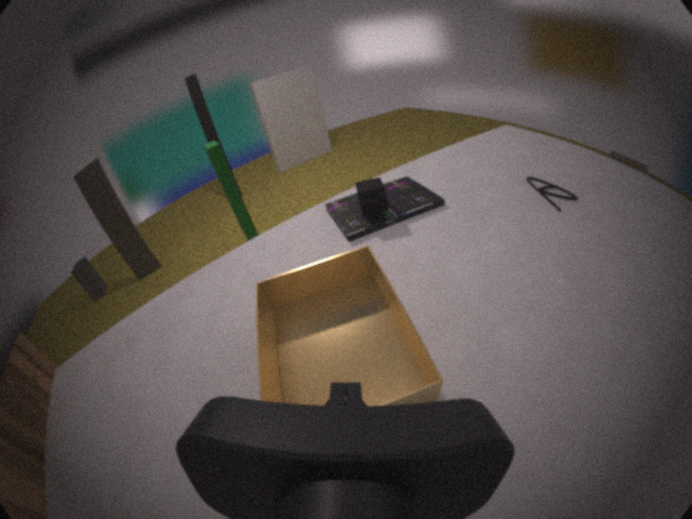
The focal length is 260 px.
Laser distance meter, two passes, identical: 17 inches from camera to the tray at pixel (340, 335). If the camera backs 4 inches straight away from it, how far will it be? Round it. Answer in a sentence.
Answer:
That would be 21 inches.
